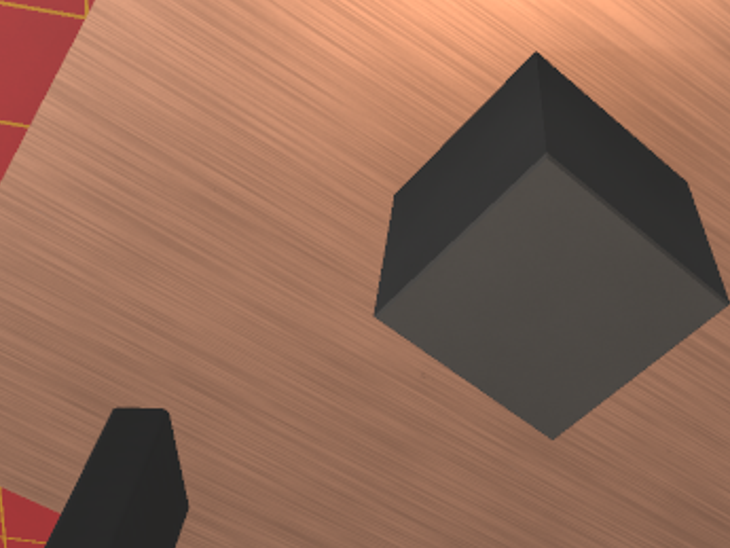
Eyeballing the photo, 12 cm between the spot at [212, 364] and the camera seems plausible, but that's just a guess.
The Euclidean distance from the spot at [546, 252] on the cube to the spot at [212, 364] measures 14 cm.
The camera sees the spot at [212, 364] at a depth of 30 cm.
